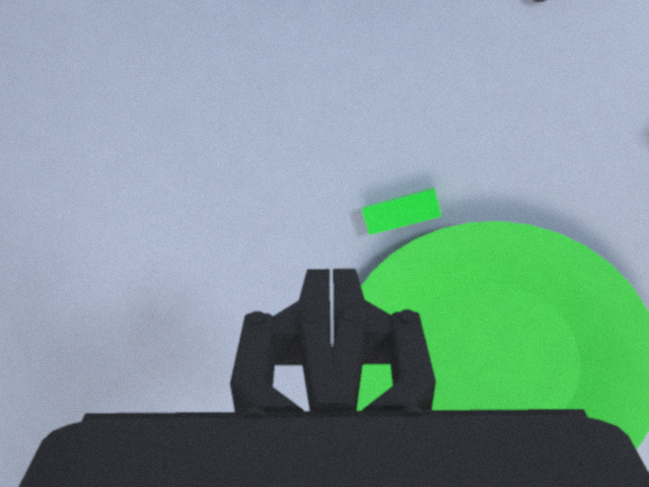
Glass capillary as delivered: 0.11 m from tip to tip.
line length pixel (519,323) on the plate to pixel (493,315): 0.018 m
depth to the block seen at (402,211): 0.362 m
